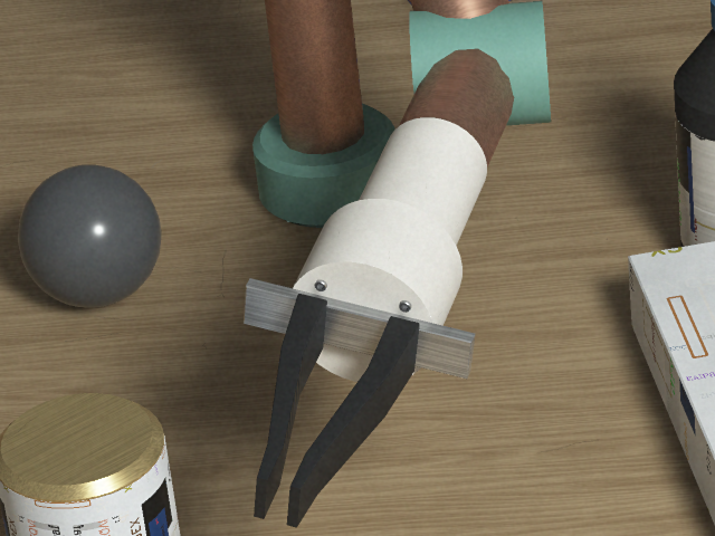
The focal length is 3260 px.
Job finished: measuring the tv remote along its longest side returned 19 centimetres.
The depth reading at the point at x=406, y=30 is 172 centimetres.
